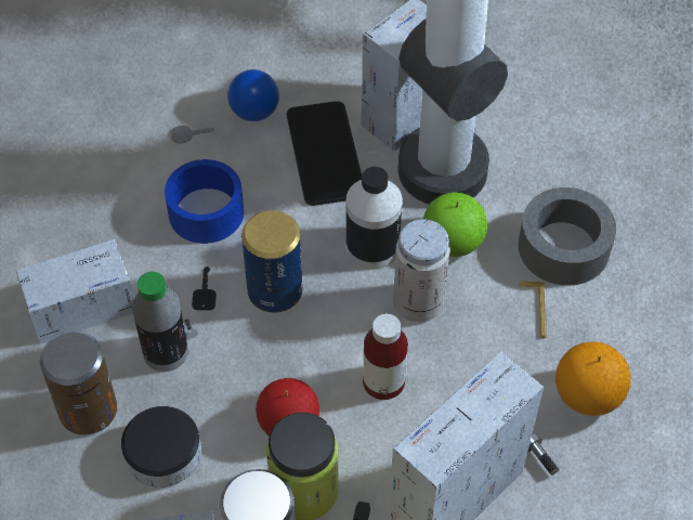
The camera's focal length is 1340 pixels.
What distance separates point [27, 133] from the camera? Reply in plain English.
Measured from the camera, point [27, 133] is 1.75 meters away.
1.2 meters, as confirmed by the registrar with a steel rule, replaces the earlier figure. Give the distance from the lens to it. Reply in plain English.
The camera is separated from point [27, 133] by 1.2 meters.
